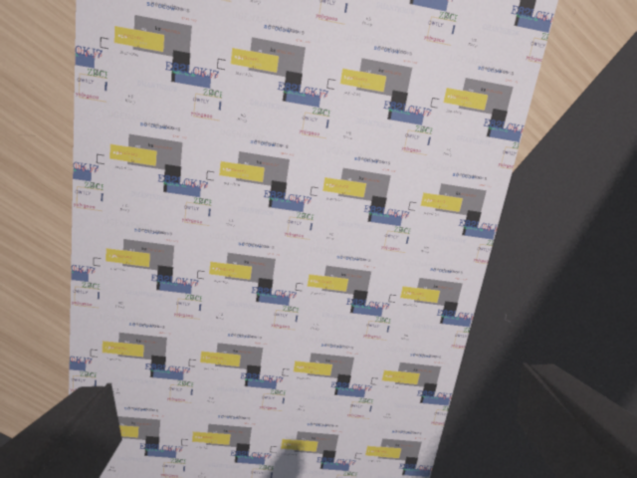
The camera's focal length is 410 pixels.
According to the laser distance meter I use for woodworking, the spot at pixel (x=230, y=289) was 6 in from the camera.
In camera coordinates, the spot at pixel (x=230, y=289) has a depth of 6 in.
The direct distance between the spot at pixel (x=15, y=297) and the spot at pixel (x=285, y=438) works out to 5 in.
